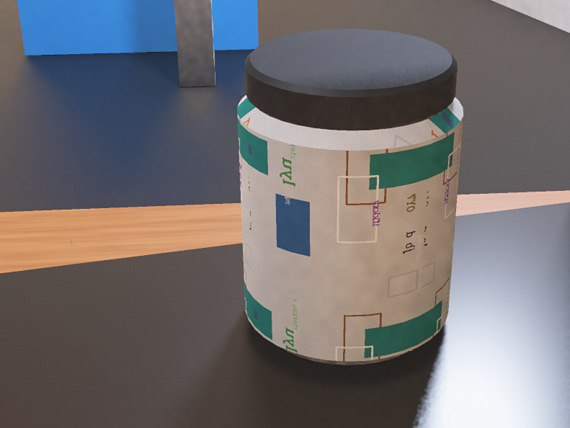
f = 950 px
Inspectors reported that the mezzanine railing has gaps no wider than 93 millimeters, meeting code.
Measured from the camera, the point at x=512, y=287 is 423 millimeters away.
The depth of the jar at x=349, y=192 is 332 millimeters.
